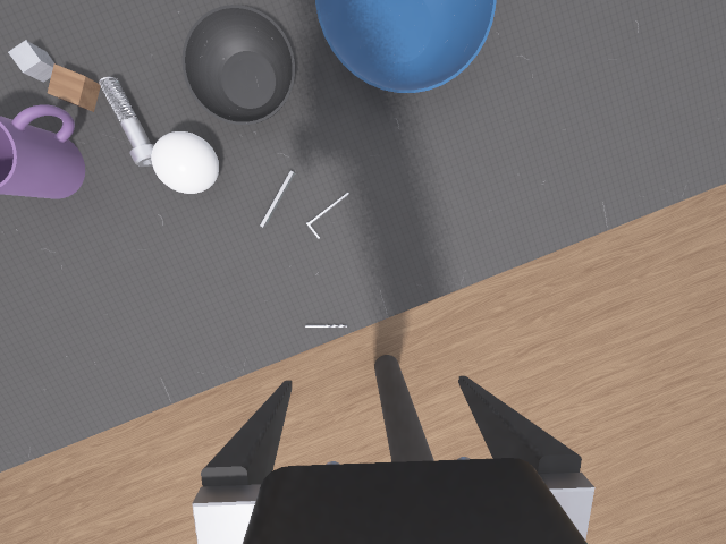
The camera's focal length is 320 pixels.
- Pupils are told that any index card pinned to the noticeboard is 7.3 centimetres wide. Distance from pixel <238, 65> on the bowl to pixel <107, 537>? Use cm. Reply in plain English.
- That's roughly 171.3 centimetres.
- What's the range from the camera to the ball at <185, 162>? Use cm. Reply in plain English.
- 33.2 centimetres.
